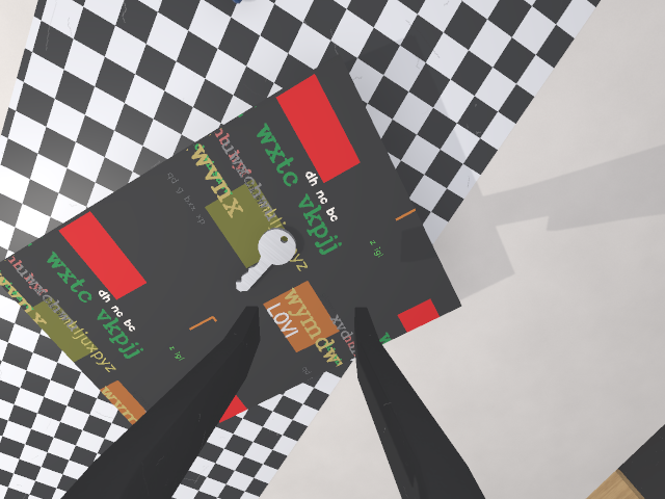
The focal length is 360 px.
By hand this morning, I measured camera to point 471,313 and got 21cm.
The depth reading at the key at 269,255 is 16.1cm.
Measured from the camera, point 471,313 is 21cm away.
